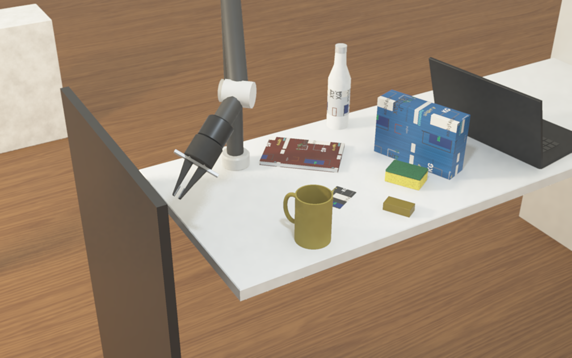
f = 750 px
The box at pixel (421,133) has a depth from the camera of 1.83 m.
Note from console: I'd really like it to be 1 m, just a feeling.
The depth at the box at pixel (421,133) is 1.83 m.
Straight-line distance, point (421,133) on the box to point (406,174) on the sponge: 0.12 m.
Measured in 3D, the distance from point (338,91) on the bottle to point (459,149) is 0.37 m.
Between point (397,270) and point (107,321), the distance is 1.05 m.
